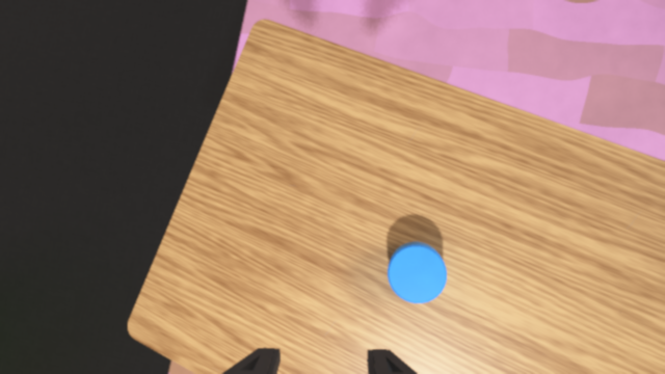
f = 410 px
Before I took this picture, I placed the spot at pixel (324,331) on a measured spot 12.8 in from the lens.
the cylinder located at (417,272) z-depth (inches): 11.2
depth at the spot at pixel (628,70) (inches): 11.7
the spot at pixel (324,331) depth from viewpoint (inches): 12.8
